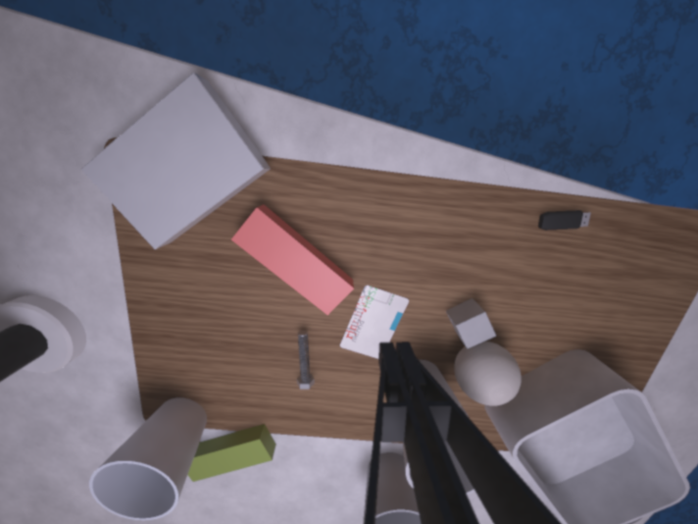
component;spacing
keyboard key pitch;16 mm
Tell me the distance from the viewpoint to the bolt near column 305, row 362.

approximately 330 mm

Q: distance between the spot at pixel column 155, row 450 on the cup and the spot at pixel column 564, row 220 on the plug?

approximately 478 mm

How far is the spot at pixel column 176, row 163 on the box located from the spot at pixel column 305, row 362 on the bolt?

approximately 241 mm

